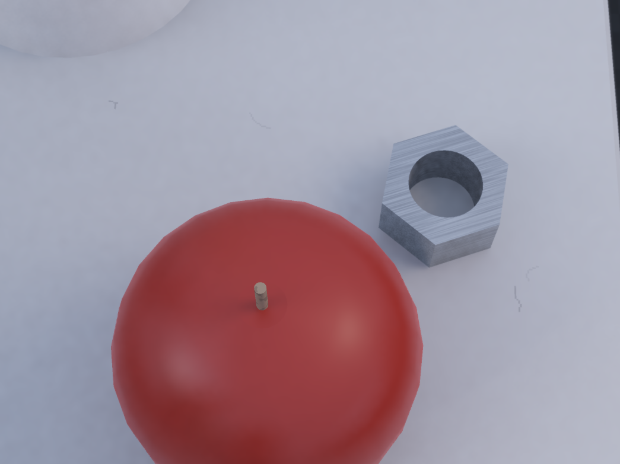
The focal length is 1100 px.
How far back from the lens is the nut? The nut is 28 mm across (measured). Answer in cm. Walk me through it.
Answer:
Real span = 2.8 cm (given)
Edge pixels: (385, 188), (502, 205)
Span in the image = sqrt((502 - 385)**2 + (205 - 188)**2) = 118 px
Distance = focal length * real span / span in the image = 1100 * 2.8 / 118 = 26.1 cm
